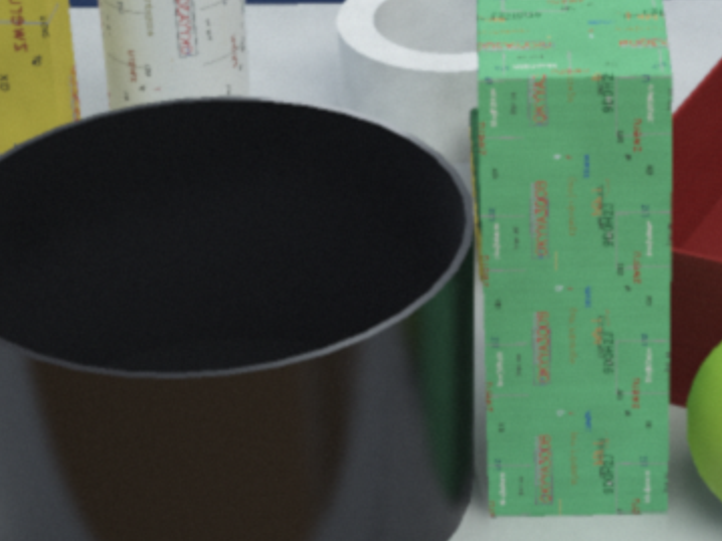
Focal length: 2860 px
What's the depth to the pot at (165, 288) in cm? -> About 117.2 cm
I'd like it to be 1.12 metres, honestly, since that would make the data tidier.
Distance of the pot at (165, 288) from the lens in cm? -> About 117.2 cm
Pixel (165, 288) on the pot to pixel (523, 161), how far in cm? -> About 22.5 cm
